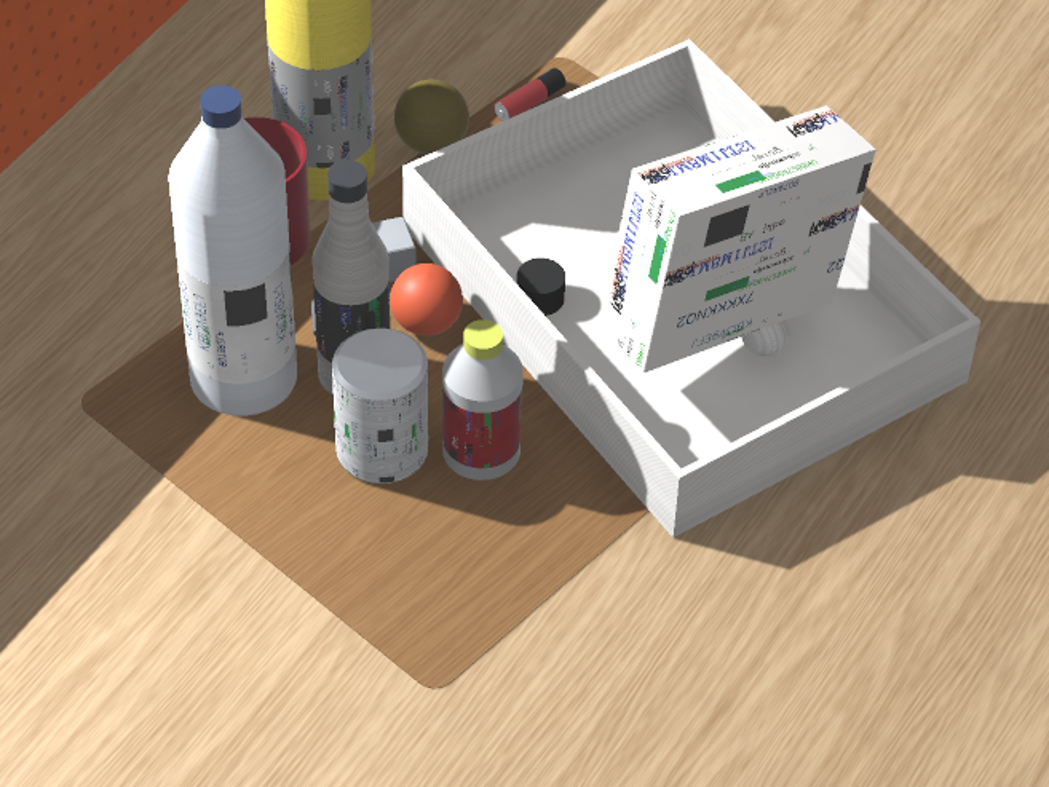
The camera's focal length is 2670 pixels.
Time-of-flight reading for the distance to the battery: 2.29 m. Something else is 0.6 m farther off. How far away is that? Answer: 2.89 m.
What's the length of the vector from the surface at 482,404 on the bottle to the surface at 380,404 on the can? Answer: 0.08 m.
